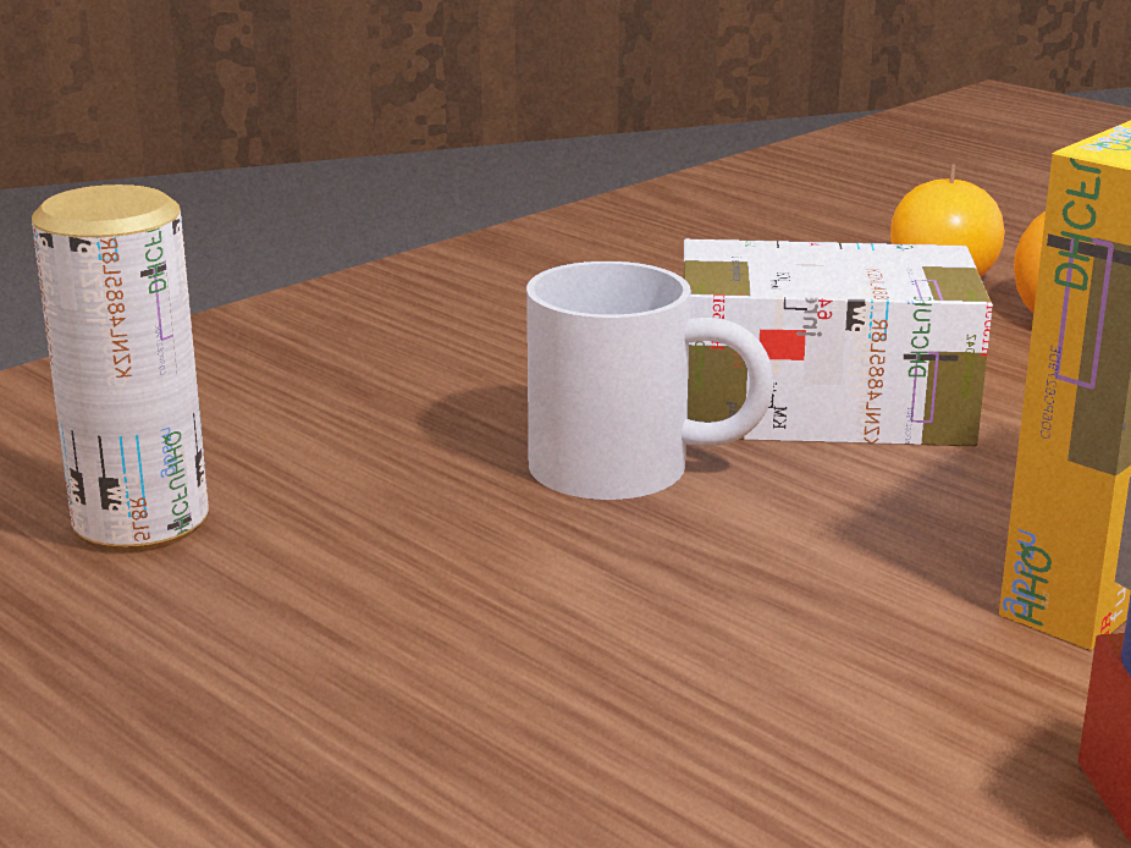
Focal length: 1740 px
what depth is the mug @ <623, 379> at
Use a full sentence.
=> The depth of the mug @ <623, 379> is 70.4 centimetres.
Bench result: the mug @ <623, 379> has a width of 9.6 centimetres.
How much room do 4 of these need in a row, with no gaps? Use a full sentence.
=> That would be 38.4 centimetres.
